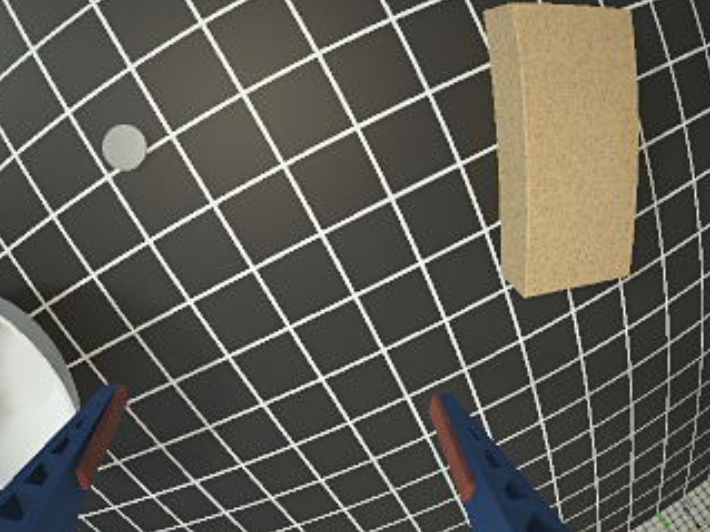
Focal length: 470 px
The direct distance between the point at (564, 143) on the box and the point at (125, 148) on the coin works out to 18.1 centimetres.
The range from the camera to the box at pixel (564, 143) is 17.6 centimetres.
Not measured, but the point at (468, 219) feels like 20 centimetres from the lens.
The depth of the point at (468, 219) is 21.4 centimetres.
